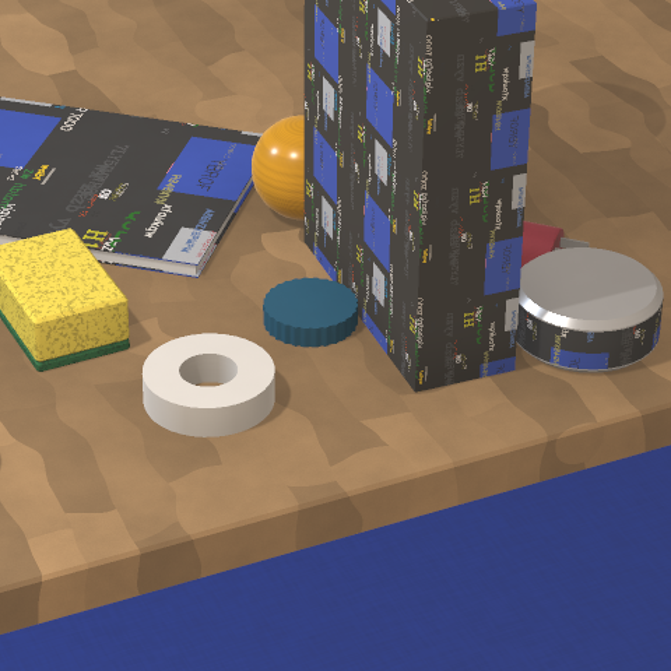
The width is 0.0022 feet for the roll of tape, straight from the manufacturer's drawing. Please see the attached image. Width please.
About 0.2 feet, going by the photo. Is 0.0022 feet a typo?
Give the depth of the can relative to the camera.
4.4 feet
